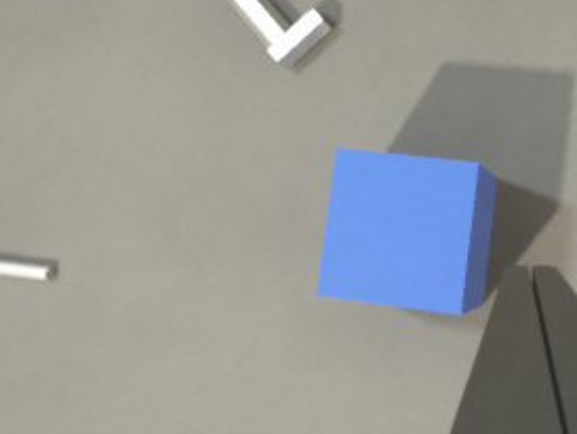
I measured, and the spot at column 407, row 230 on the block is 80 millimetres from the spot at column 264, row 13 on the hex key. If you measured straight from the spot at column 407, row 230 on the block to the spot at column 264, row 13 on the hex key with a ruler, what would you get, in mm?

80

